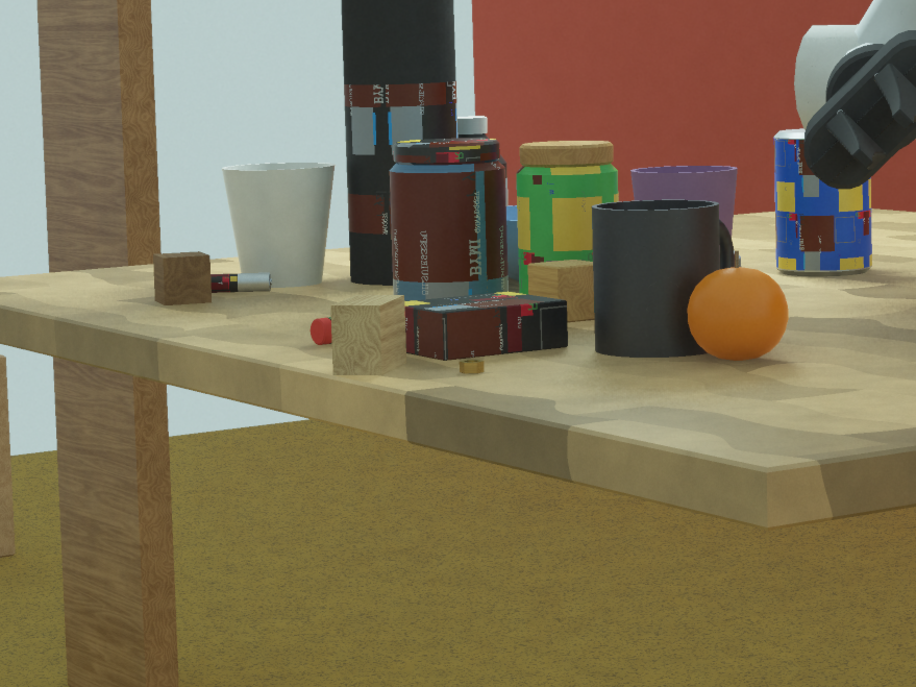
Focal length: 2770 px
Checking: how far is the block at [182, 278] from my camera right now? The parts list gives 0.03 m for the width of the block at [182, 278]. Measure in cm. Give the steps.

True size ~ 3.0 cm (from the question)
Opposite edges: (155, 279), (210, 277)
Size in pixels = sqrt((210 - 155)**2 + (279 - 277)**2) = 55 px
Depth = focal length * true size / size in pixels = 2770 * 3.0 / 55 = 151.1 cm
